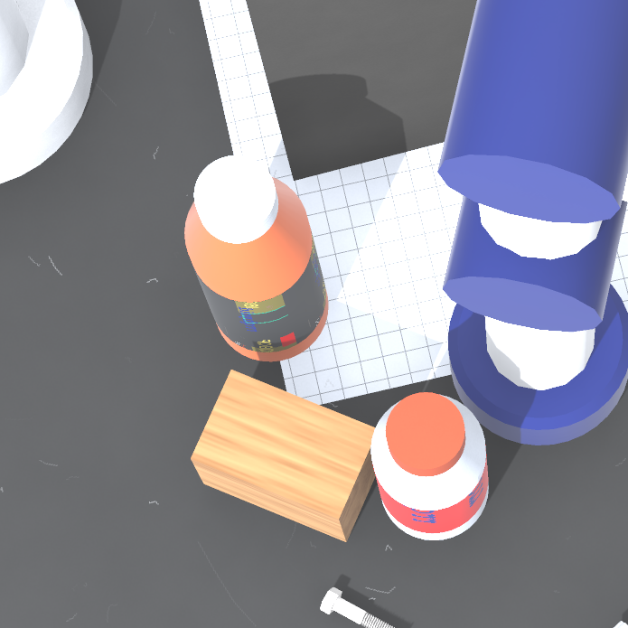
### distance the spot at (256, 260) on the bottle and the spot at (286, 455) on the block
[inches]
A straight line from the spot at (256, 260) on the bottle to the spot at (286, 455) on the block would be 3.7 inches long.

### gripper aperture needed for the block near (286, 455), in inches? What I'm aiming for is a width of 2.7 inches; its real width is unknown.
Edge to edge, the block near (286, 455) spans 2.8 inches.

